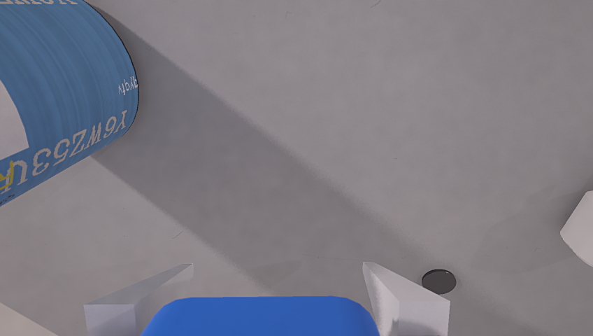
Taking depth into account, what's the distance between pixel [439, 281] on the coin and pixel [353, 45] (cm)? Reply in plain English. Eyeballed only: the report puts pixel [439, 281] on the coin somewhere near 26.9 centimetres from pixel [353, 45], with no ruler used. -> Roughly 13.5 centimetres in a straight line.
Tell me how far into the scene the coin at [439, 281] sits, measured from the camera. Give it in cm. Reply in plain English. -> It's about 17.5 centimetres away.
